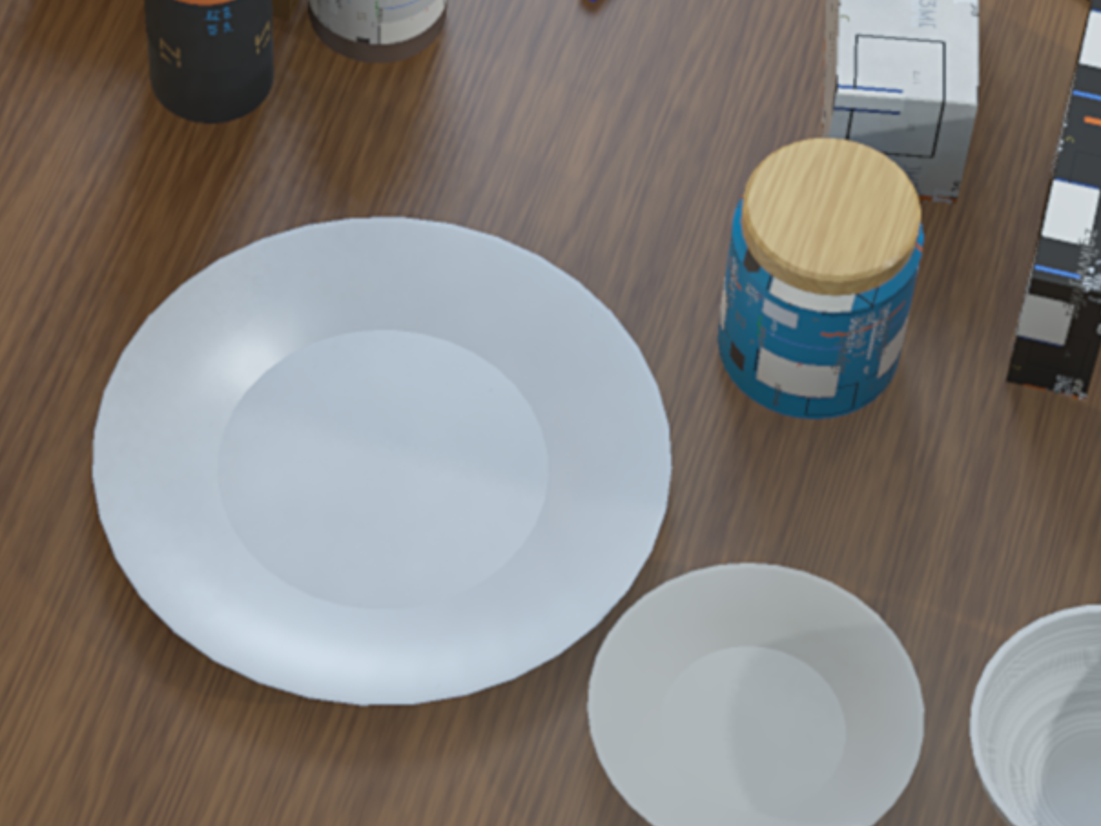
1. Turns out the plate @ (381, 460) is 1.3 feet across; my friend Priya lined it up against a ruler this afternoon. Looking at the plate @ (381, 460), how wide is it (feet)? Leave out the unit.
1.3
